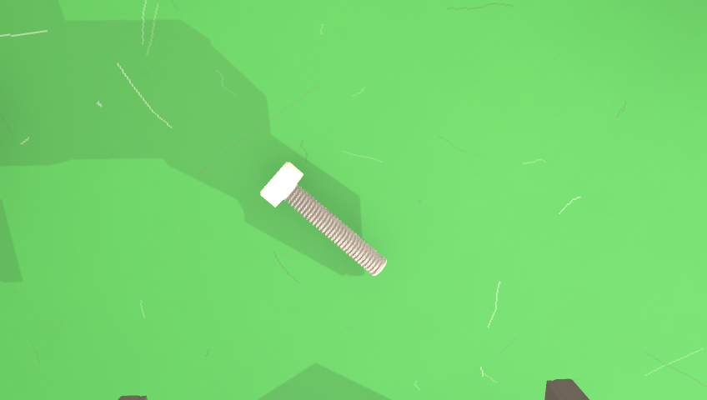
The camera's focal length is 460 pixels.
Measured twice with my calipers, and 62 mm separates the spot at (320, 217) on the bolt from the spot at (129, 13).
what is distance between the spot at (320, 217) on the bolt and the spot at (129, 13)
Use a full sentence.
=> A straight line from the spot at (320, 217) on the bolt to the spot at (129, 13) would be 62 mm long.
